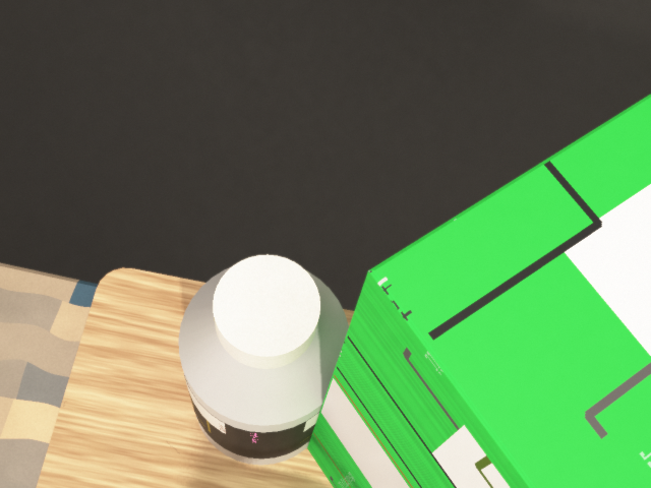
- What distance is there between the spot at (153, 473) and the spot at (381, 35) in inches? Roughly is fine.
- 39in
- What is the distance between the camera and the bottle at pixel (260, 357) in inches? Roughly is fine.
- 9in
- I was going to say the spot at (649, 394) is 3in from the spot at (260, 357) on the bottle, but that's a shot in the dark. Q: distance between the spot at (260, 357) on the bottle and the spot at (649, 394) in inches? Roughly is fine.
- 4in
